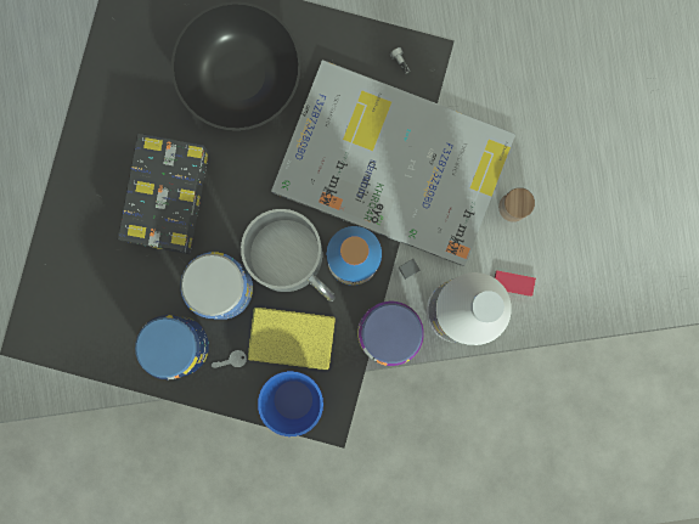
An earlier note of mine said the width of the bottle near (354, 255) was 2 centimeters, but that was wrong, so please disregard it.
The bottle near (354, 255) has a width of 6 centimeters.
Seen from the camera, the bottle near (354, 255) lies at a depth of 127 centimeters.
